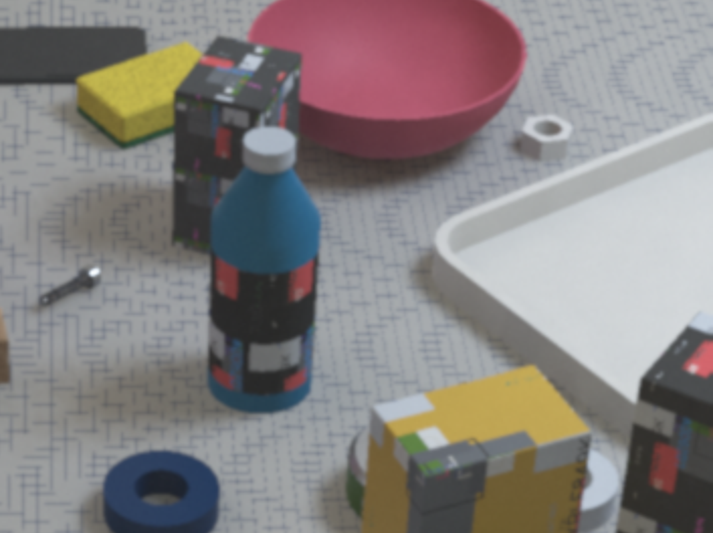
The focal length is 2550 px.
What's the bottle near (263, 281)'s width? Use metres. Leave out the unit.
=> 0.06
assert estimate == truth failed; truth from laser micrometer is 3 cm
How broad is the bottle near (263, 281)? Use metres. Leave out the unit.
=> 0.03
